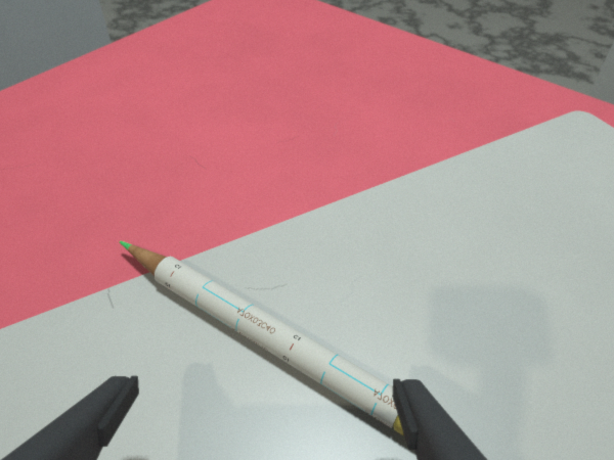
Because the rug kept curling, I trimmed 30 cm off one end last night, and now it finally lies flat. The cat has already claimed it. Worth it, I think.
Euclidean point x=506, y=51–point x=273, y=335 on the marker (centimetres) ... 214.2
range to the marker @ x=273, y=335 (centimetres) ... 17.9
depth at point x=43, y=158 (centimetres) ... 26.2
